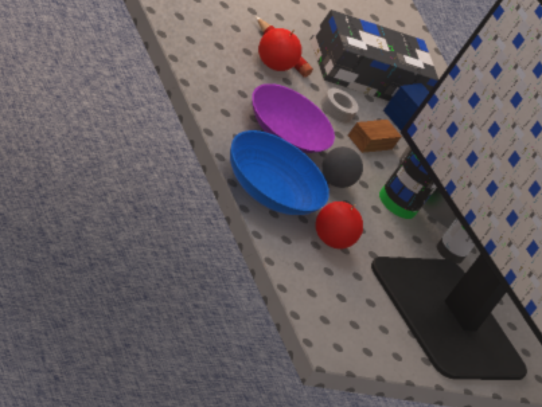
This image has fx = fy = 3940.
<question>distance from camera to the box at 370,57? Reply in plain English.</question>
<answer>The scene depth at the box at 370,57 is 5.6 meters.</answer>
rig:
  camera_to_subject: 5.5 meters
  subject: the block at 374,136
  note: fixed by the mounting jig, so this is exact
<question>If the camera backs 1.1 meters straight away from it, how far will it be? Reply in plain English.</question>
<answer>It works out to 6.6 meters.</answer>
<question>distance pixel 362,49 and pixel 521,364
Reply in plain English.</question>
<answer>In the real scene, pixel 362,49 and pixel 521,364 are separated by 0.57 meters, point to point.</answer>
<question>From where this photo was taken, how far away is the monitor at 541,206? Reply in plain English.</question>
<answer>Along the camera's viewing axis, the monitor at 541,206 is 5.17 meters out.</answer>
